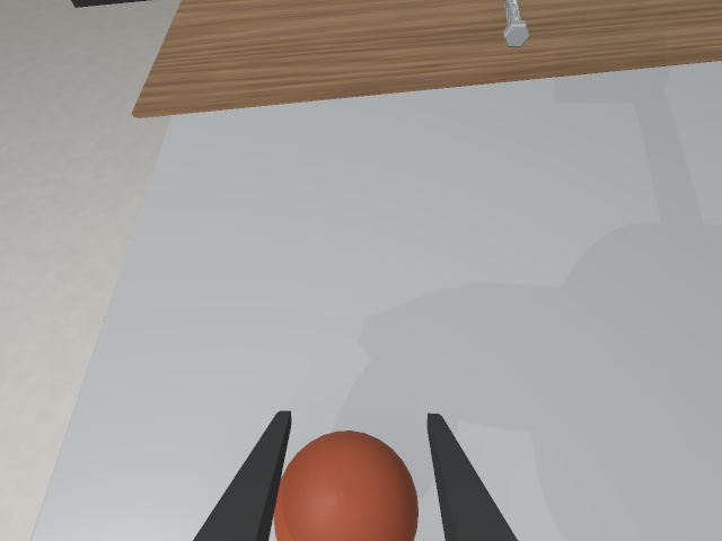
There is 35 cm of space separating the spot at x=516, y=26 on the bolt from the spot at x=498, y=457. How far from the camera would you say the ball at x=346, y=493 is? 12.3 cm from the camera.
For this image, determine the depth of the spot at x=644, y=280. Depth: 21.8 cm.
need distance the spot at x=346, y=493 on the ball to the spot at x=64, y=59 356.5 cm
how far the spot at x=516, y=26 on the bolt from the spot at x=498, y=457 Using the given value, 35 cm.
